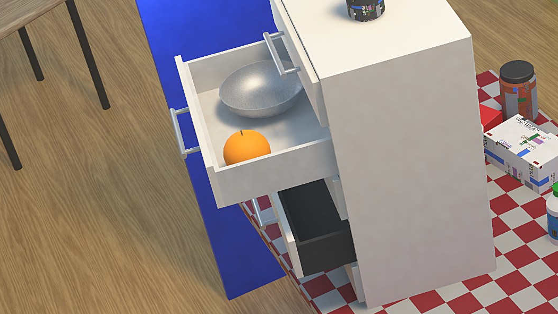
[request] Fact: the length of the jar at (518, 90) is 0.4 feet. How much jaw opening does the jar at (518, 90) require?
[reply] Roughly 0.3 feet.
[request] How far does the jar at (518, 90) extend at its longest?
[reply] 0.4 feet.
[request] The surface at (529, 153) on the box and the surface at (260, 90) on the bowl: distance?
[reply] Roughly 1.9 feet.
